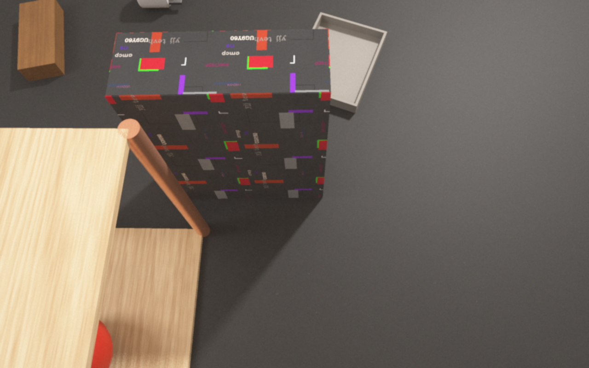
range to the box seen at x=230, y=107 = 35.5 centimetres.
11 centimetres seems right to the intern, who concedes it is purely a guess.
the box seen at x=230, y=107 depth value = 35.5 centimetres.
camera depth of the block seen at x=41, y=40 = 60.4 centimetres.
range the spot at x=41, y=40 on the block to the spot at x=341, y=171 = 42.7 centimetres.
